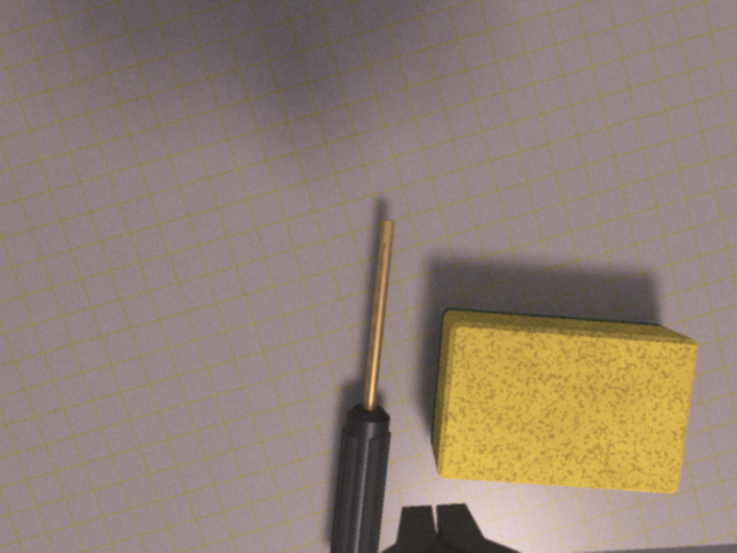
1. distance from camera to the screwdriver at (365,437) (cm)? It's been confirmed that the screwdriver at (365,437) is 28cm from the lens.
28
